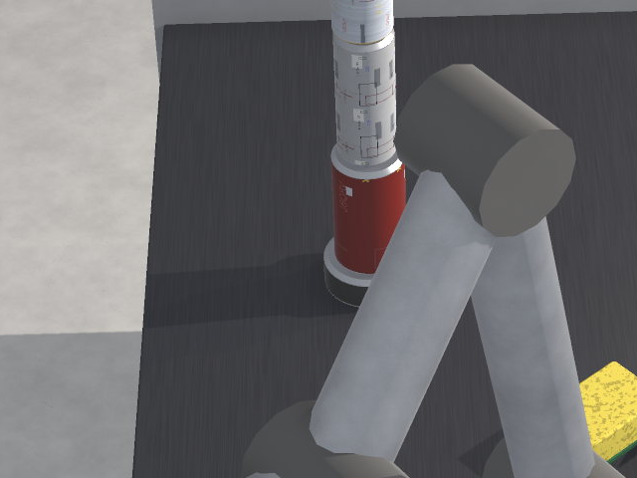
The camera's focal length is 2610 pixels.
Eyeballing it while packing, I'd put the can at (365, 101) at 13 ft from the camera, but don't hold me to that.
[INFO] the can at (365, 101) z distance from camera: 7 ft
